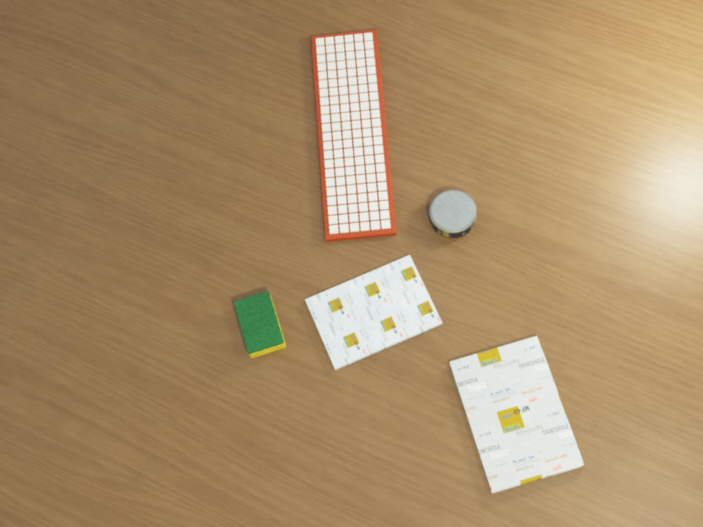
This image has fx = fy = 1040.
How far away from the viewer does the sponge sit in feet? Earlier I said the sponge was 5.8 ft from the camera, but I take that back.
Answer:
6 ft
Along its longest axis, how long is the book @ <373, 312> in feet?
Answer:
0.7 ft
